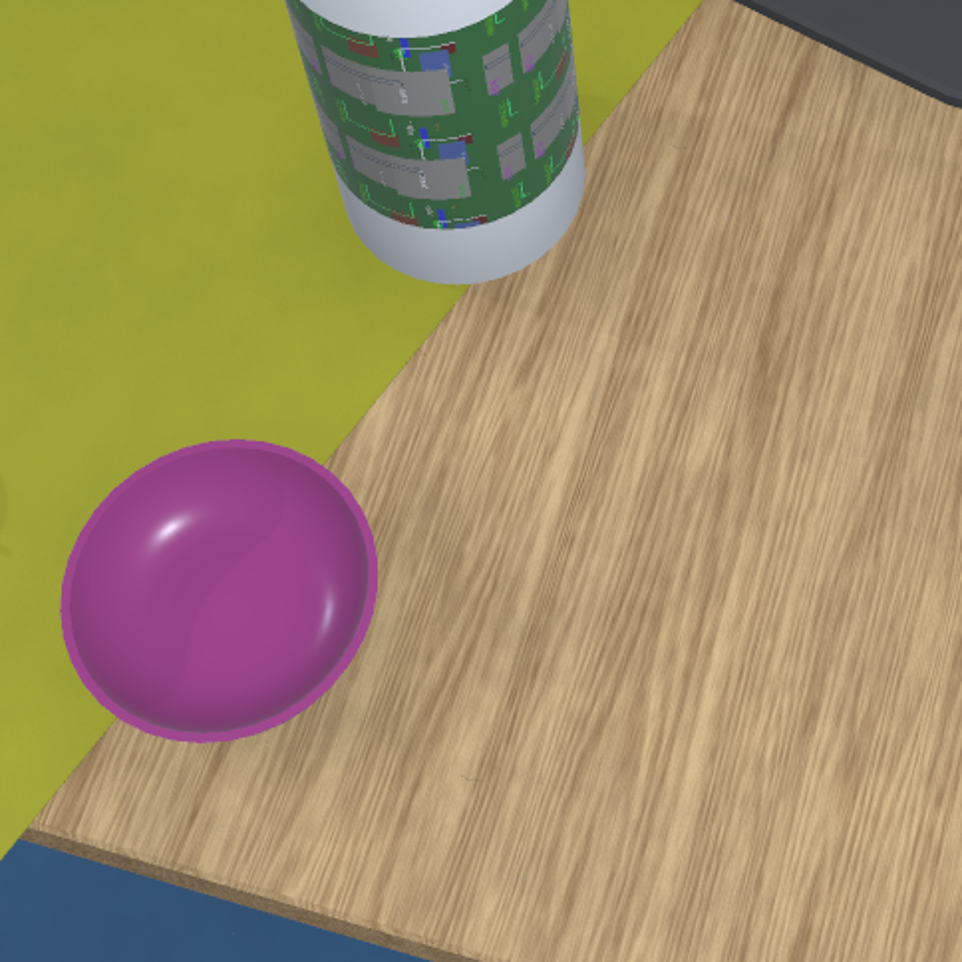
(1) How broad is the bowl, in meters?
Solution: 0.1
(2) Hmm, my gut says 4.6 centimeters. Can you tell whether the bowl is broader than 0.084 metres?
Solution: Yes
